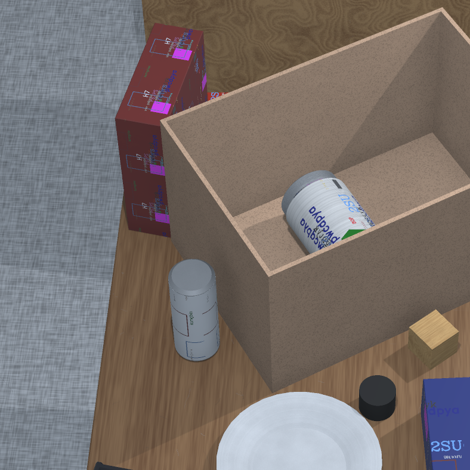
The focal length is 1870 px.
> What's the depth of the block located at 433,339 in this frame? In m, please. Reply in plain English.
The distance from the camera to the block located at 433,339 is 2.18 m.
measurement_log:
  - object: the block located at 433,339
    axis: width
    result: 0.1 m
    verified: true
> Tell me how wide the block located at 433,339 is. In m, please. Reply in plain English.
The block located at 433,339 has a width of 0.1 m.
